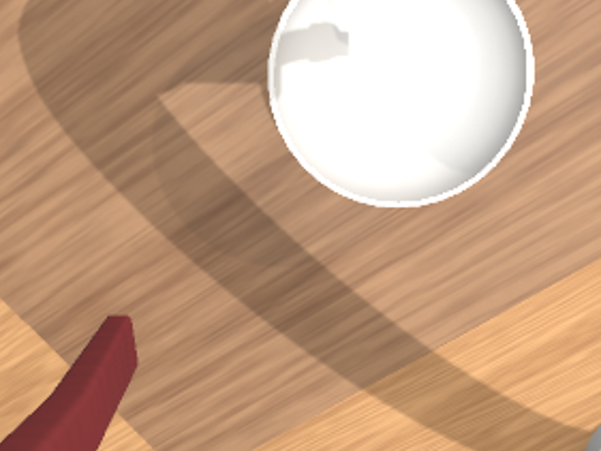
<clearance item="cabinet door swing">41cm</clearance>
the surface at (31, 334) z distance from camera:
51cm
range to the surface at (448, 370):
50cm
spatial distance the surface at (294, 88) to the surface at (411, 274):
14cm
